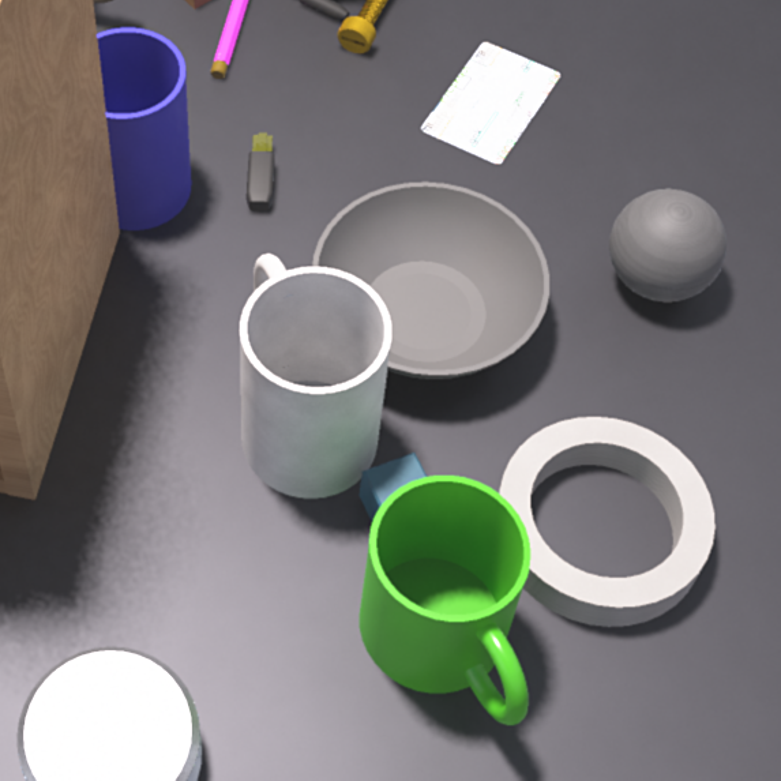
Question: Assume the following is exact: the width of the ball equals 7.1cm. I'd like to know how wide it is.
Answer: 7.1cm

